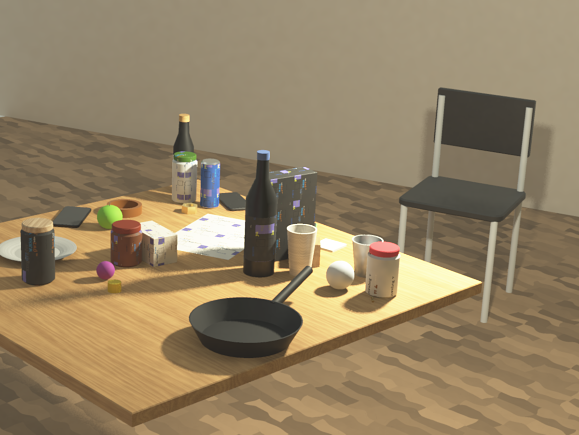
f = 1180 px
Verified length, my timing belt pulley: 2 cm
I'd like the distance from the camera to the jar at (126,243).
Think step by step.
True span ~ 11.6 cm
Edge pixels: (126, 219), (126, 267)
Apparent span = 267 - 219 = 48 px
Depth = focal length * true span / apparent span = 1180 * 11.6 / 48 = 285.2 cm
